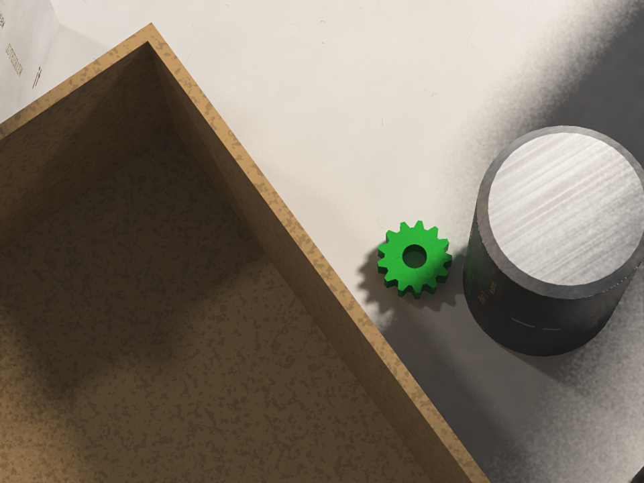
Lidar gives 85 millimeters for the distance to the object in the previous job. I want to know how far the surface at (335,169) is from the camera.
I'd estimate 882 millimeters.
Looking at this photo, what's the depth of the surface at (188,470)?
Maybe 849 millimeters.
